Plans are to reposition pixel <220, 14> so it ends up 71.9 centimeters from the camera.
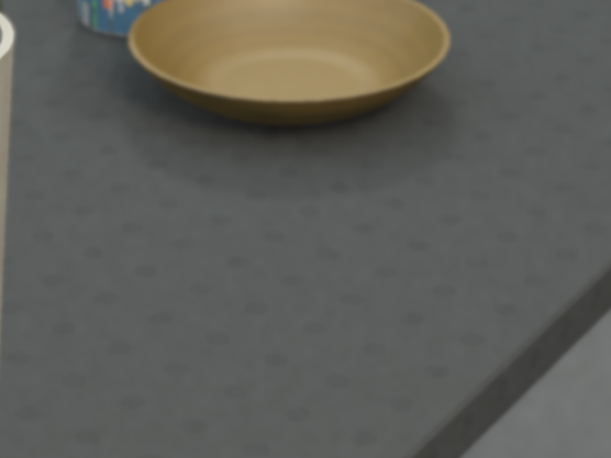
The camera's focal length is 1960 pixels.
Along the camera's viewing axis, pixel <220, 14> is 118.2 centimeters out.
